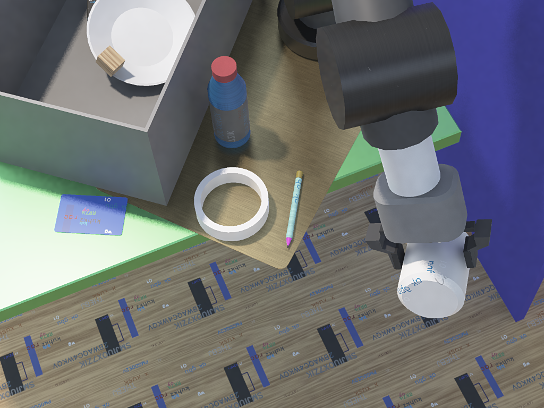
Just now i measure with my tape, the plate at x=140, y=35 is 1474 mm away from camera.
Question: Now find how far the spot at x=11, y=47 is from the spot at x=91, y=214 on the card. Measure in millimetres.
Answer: I get 273 mm.

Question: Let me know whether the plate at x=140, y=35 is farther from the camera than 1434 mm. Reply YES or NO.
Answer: YES

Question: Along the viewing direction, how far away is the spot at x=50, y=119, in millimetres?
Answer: It's 1258 mm away.

